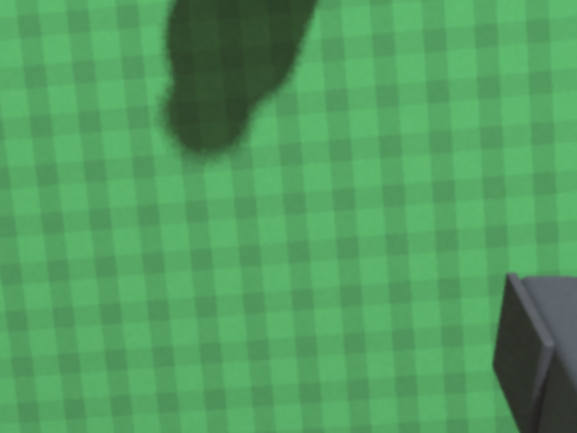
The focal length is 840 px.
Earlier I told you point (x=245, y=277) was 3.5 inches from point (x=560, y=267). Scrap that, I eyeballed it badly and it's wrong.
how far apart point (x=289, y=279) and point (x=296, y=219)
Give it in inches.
0.9
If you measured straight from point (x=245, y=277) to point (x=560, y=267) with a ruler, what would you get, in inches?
4.4
